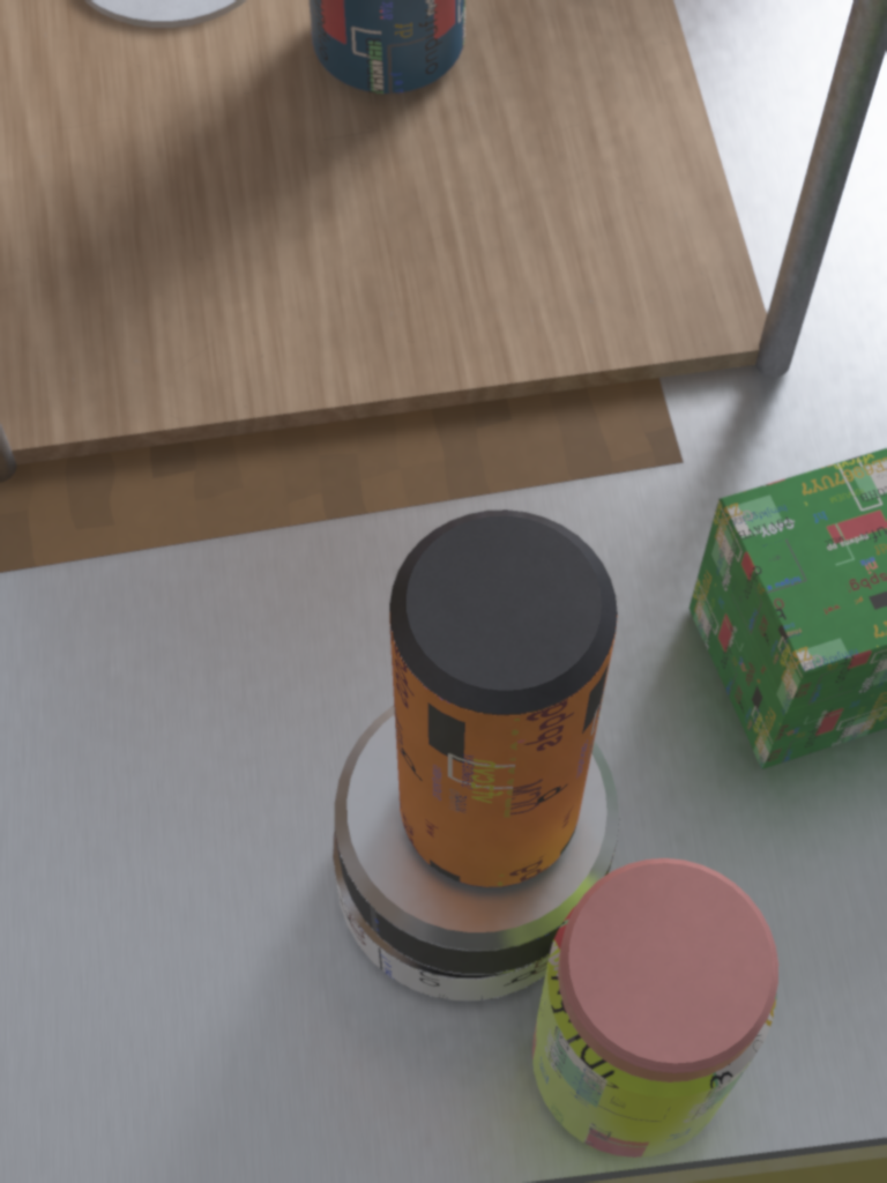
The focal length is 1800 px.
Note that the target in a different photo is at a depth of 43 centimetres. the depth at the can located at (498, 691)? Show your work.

Physical span ~ 5.0 cm
Opposite edges: (394, 698), (602, 698)
Apparent span = 602 - 394 = 208 px
Distance = focal length * physical span / apparent span = 1800 * 5.0 / 208 = 43.3 cm
